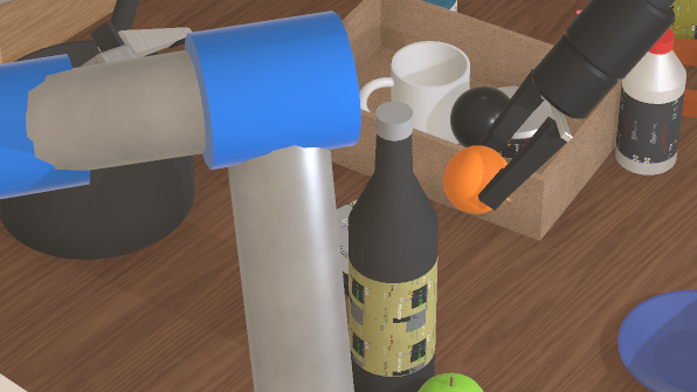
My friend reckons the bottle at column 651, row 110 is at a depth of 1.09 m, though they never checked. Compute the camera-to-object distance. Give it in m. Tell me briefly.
About 2.01 m from the camera.
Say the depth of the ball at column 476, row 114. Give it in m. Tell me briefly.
Its depth is about 2 m.
